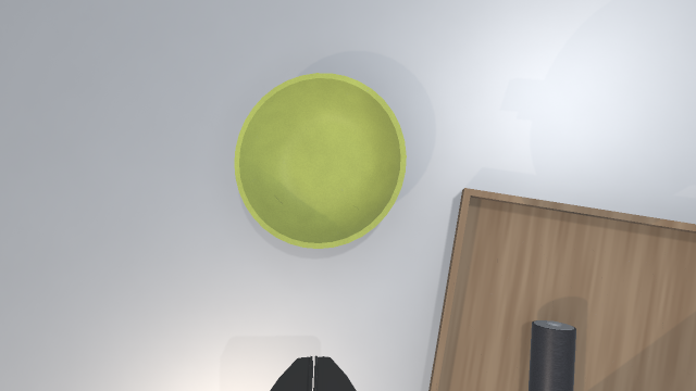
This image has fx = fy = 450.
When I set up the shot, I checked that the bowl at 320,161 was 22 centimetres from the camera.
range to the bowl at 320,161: 22 centimetres
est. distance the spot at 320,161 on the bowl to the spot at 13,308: 19 centimetres
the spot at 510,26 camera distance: 21 centimetres
